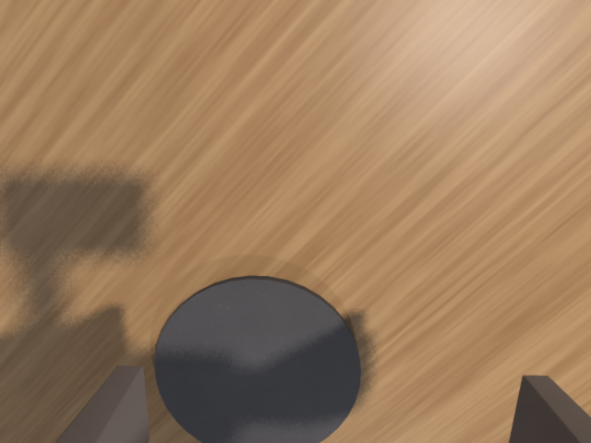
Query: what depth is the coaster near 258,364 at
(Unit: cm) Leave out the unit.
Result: 18.4
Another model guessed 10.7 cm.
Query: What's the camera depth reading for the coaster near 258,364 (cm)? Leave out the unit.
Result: 18.4
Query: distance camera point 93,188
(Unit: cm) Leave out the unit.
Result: 16.8
